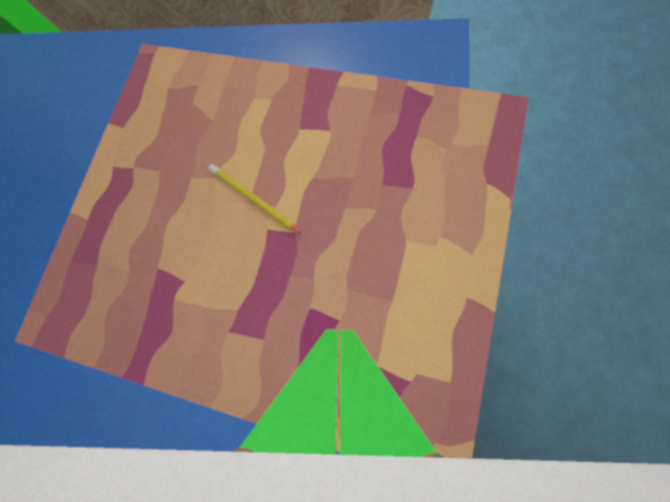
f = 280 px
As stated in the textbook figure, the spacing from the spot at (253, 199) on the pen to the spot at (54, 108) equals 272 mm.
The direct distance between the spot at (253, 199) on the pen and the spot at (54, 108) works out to 272 mm.
